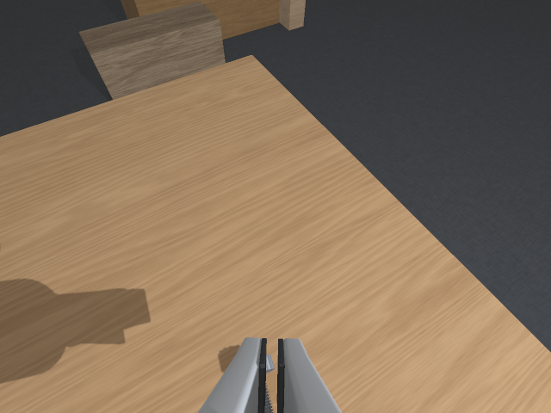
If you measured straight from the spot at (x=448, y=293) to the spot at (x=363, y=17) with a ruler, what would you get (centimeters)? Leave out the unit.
245.4
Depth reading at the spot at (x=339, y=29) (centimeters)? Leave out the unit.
211.6
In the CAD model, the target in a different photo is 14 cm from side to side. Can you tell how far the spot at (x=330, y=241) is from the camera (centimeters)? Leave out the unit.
31.2
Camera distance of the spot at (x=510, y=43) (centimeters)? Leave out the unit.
205.7
